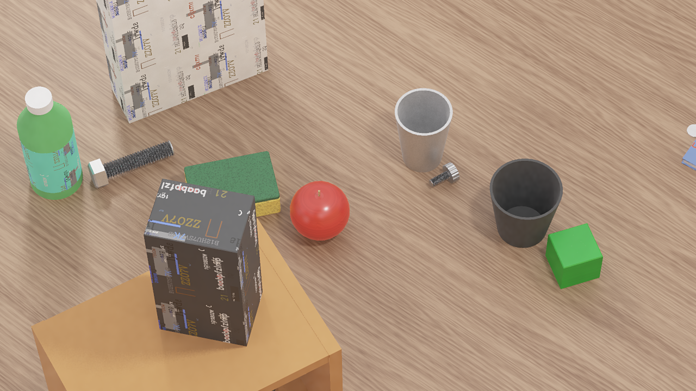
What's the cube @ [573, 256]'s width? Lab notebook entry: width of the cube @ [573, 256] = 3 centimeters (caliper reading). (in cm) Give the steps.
Actual size ≈ 3.0 cm (as stated)
There's nothing to calculate: the width is 3.0 cm.
